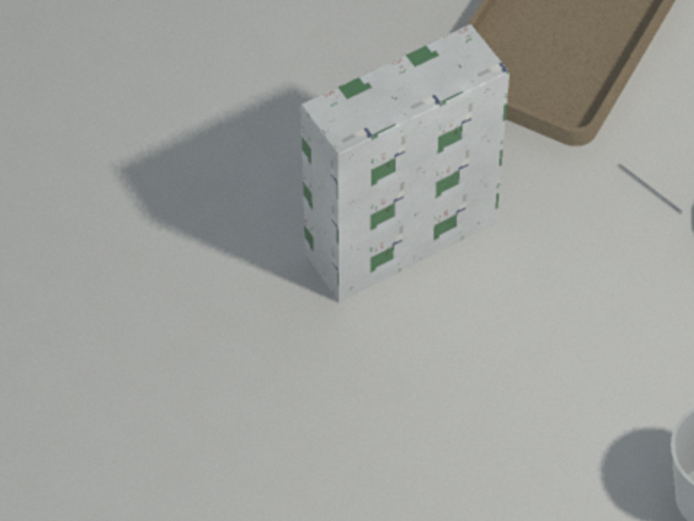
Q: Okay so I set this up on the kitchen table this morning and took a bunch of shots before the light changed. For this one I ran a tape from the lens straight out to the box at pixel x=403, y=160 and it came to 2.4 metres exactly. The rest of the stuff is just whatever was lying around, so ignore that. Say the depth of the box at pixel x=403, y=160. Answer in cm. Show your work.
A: Distance ≈ 240.0 cm (from the question)
There's nothing to calculate: the depth is 240.0 cm.
